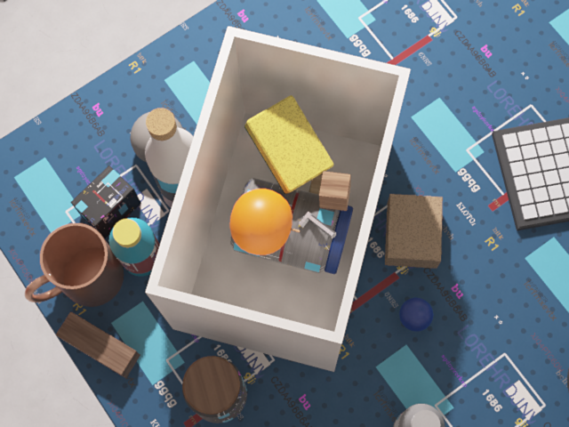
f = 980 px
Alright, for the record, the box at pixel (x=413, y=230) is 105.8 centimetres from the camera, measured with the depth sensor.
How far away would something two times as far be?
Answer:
211.6 centimetres
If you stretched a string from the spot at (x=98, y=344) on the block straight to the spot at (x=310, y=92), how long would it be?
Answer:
34.9 centimetres
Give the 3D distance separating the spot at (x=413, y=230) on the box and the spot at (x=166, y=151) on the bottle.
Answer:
28.8 centimetres
